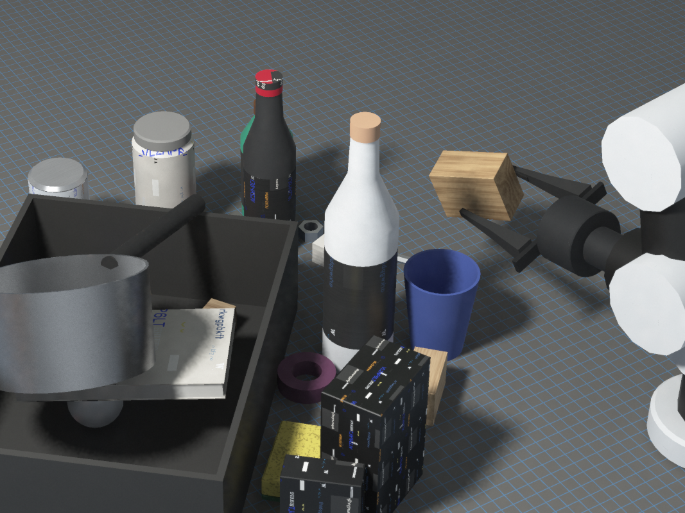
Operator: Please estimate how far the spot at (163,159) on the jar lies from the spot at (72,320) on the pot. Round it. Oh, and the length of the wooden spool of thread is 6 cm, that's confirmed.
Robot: 39 cm
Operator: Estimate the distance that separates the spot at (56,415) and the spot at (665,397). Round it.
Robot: 63 cm
